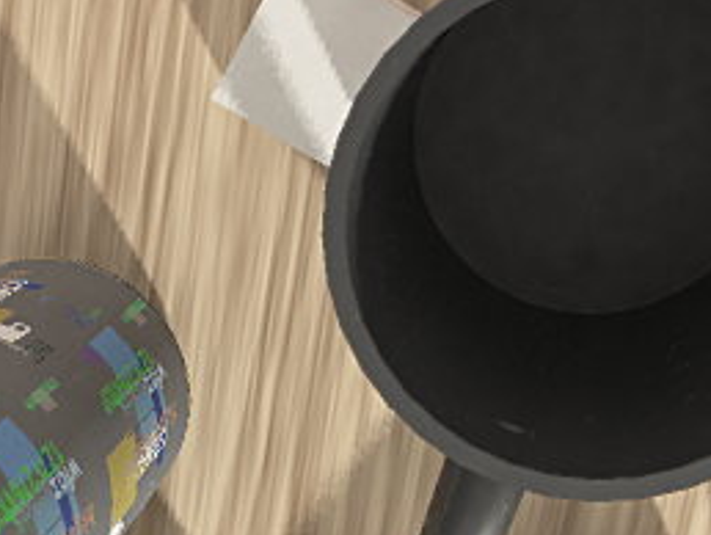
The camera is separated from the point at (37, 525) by 22cm.
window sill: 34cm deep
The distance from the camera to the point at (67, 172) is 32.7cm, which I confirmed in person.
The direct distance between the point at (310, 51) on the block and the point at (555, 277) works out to 6.5cm.
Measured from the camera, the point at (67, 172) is 32.7cm away.
